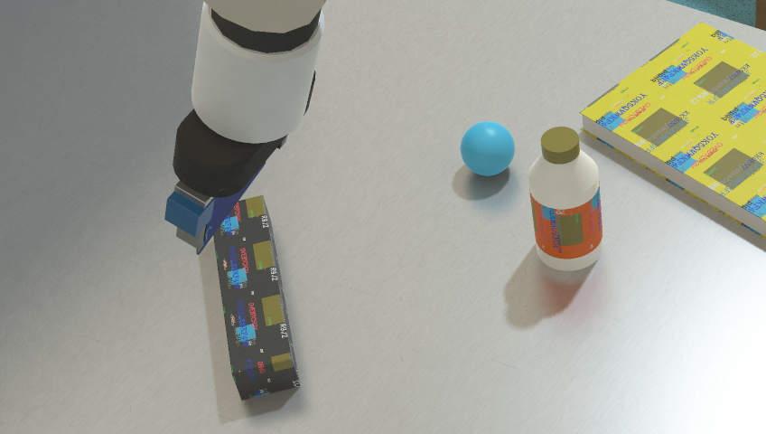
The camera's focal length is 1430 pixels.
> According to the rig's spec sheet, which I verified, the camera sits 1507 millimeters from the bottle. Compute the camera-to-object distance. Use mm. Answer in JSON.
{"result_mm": 1507}
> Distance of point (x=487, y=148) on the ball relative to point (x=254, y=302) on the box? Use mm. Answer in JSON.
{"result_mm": 330}
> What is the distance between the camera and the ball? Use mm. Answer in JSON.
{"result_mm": 1663}
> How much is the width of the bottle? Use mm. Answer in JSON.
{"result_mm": 73}
